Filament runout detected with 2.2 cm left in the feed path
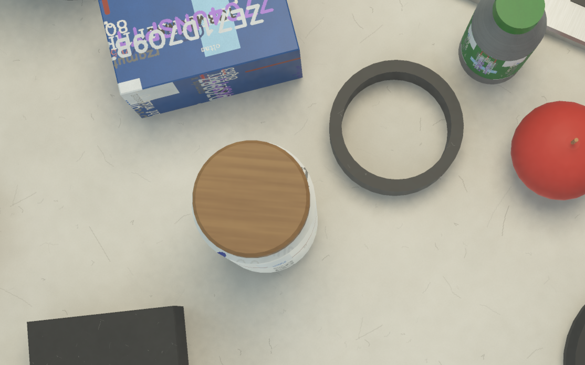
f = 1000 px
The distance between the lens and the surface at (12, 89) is 72.7 cm.
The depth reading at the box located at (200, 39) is 64.7 cm.
